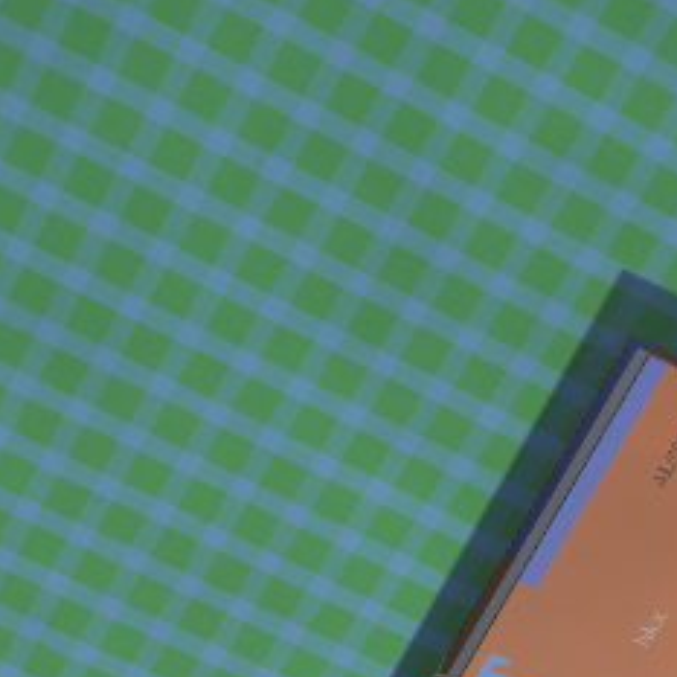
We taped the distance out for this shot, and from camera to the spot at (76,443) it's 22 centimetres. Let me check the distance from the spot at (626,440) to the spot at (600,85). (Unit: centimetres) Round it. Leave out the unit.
6

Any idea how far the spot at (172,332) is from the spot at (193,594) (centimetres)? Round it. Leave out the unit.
5

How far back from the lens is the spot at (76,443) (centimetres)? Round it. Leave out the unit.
22

